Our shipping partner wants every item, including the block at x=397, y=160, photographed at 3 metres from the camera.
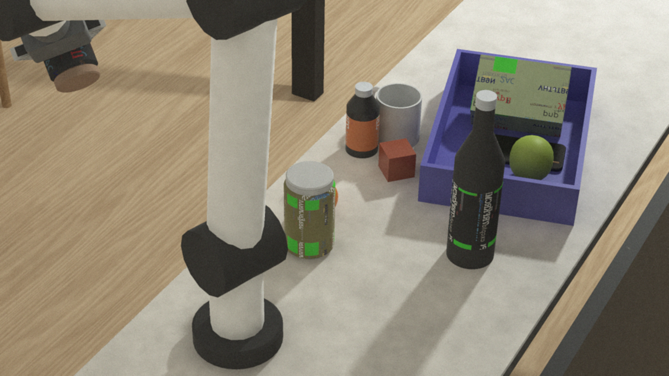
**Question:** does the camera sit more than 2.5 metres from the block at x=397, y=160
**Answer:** no

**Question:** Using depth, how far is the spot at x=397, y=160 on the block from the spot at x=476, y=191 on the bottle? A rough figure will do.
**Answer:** 0.3 metres

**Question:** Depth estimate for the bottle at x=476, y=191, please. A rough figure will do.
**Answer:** 1.9 metres

